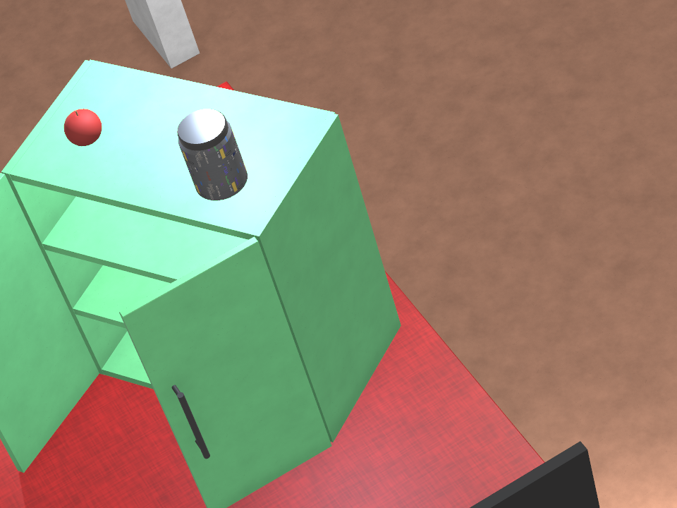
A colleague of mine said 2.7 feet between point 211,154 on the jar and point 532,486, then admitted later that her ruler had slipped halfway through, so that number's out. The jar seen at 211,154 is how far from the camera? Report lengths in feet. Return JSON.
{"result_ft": 10.6}
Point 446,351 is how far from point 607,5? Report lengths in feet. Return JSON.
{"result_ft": 5.4}
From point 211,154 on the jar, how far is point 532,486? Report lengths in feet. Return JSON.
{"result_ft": 2.3}
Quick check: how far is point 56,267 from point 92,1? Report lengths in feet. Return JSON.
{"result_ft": 6.6}
